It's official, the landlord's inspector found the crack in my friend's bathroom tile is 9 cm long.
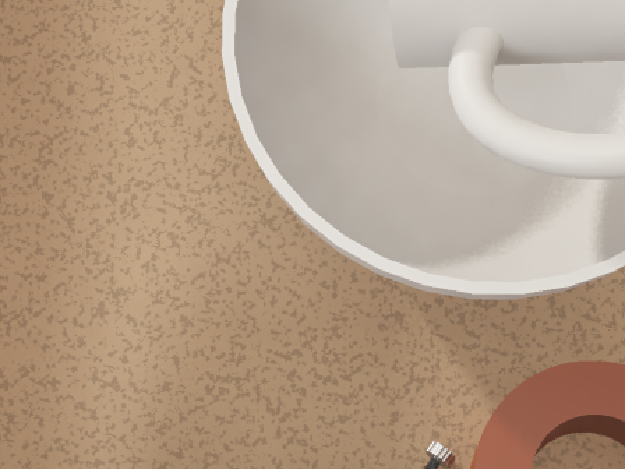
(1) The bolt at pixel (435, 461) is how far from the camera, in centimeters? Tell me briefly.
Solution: 55.8 centimeters.
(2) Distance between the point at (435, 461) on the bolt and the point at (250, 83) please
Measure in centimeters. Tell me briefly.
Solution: Just about 10.4 centimeters.
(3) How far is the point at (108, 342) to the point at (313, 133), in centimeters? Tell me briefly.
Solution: Around 7.5 centimeters.
